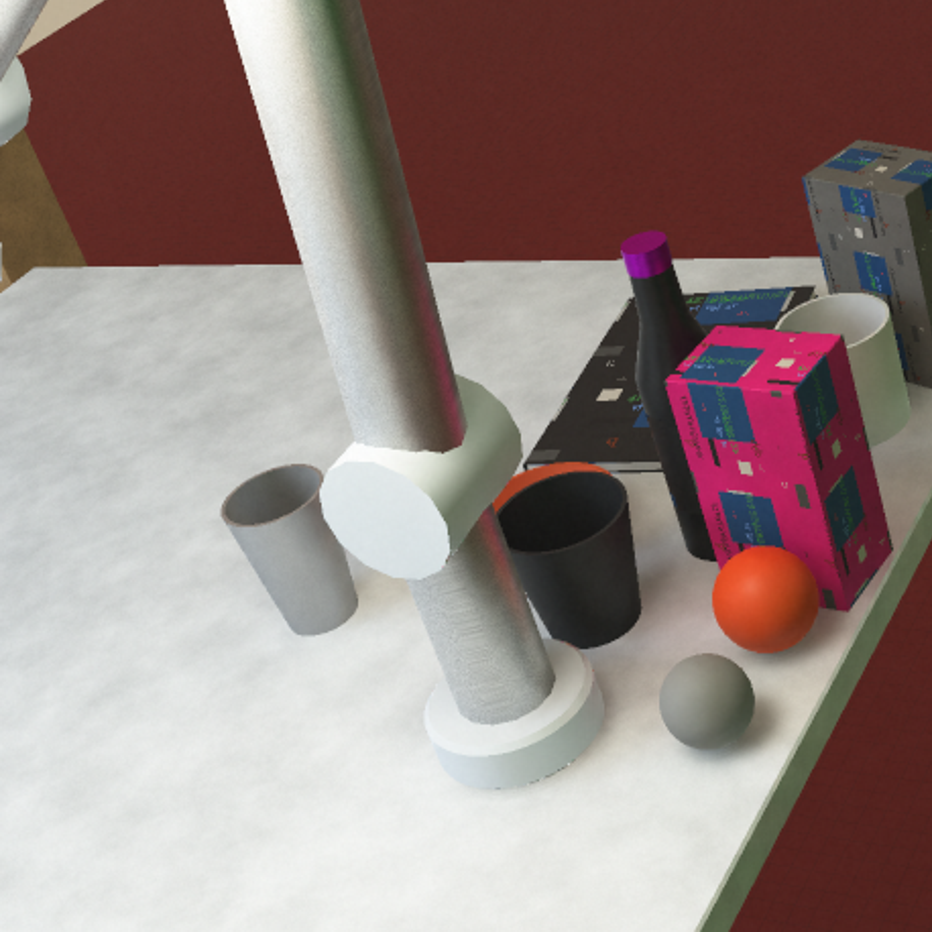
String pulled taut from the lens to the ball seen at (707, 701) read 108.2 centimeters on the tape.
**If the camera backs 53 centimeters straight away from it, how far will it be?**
161.2 centimeters

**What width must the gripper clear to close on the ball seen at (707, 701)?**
5.5 centimeters

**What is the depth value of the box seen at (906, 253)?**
132.8 centimeters

